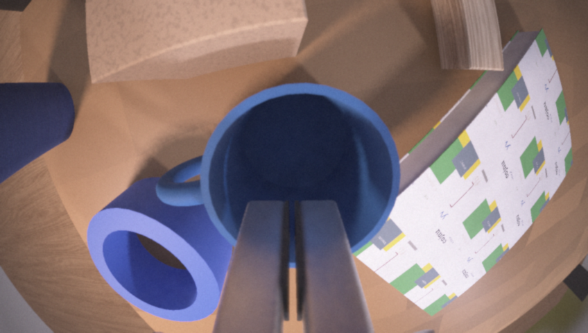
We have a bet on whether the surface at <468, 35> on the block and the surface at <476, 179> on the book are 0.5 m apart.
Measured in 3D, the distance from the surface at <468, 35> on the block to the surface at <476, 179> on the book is 0.095 m.
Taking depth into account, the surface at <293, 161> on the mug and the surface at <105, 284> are 1.75 m apart.
